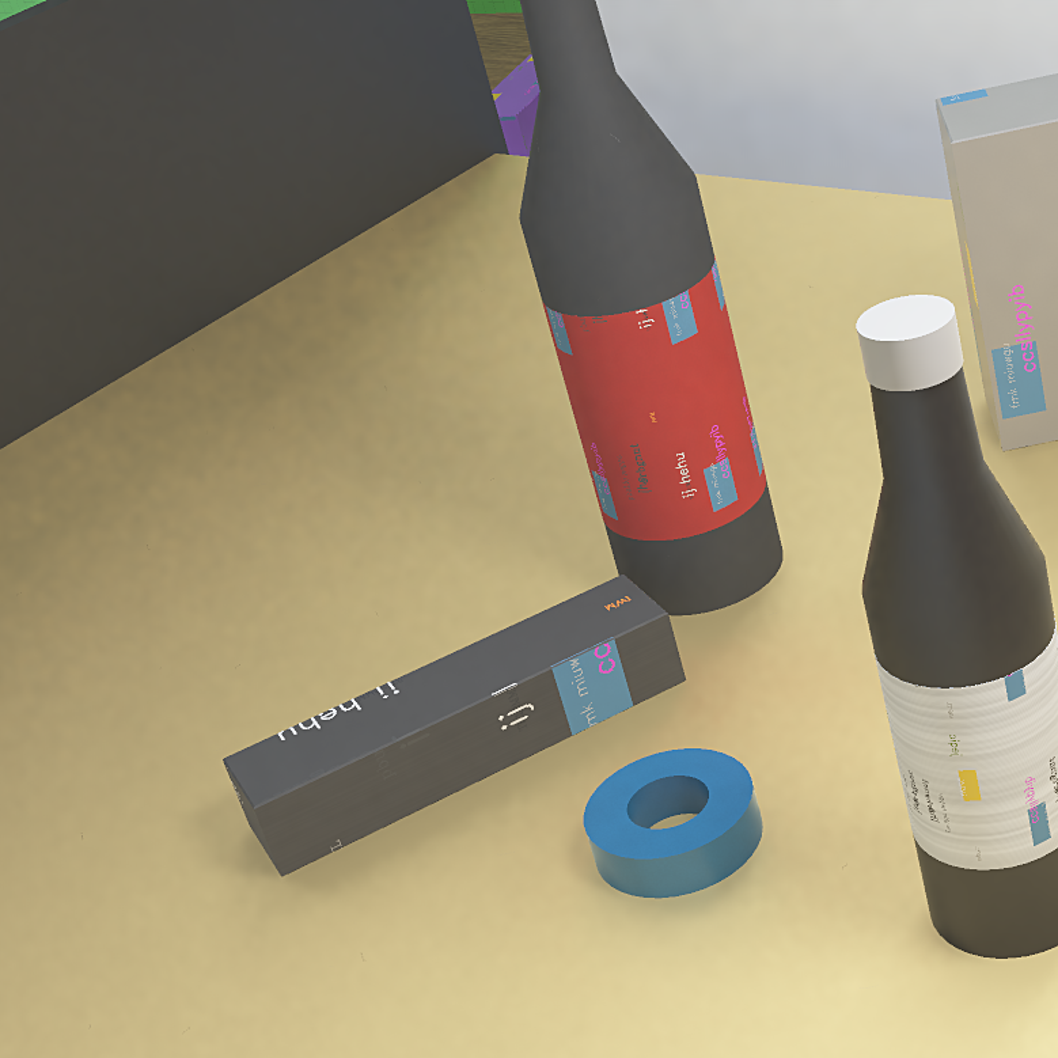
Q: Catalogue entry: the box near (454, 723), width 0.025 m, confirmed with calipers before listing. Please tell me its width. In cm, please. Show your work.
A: True span = 2.5 cm (given)
So the width is 2.5 cm.
